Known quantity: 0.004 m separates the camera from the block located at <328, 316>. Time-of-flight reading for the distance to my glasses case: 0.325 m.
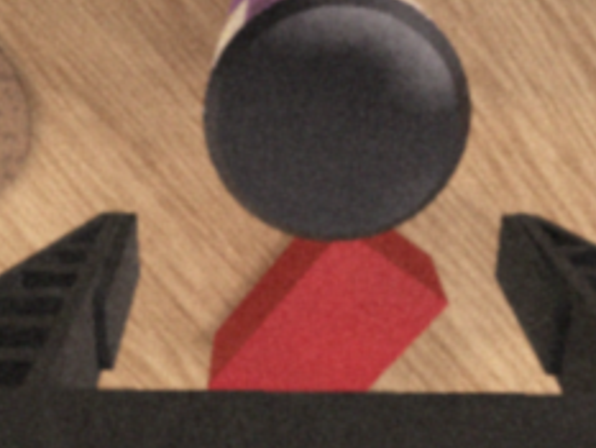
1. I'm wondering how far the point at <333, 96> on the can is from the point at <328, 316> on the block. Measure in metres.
Looks like 0.136 m.
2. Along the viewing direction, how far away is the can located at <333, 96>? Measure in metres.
I'd estimate 0.2 m.
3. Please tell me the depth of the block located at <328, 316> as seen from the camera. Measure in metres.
Roughly 0.32 m. The 0.004 m figure must have the wrong number or unit.
